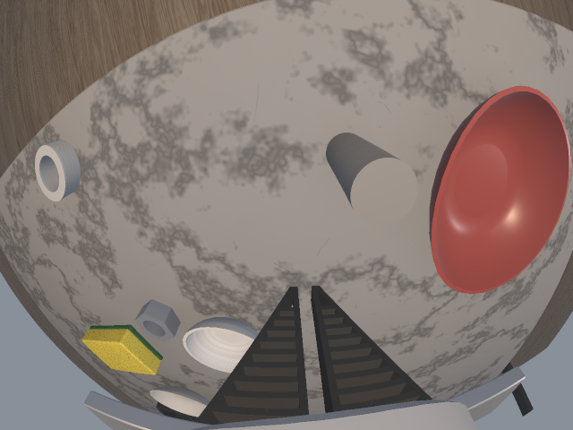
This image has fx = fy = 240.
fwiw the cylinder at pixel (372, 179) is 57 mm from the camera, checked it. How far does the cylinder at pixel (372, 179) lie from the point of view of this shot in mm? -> 57 mm
